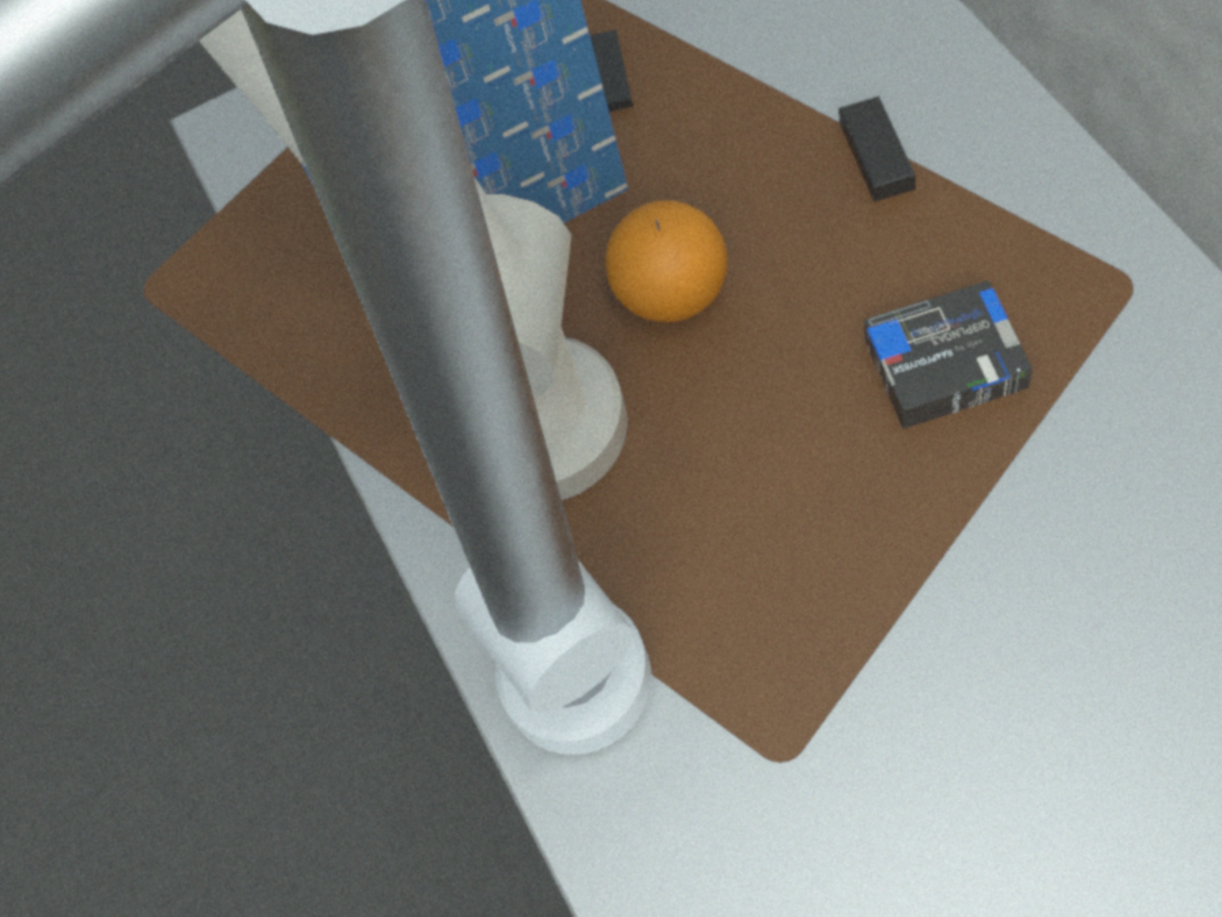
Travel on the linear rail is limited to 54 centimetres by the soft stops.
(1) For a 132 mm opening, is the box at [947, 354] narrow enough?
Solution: yep
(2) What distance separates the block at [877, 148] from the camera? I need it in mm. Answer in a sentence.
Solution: The depth of the block at [877, 148] is 1097 mm.
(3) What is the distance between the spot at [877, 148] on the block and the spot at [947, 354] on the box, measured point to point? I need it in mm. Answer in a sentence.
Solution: The straight-line distance between the spot at [877, 148] on the block and the spot at [947, 354] on the box is 179 mm.
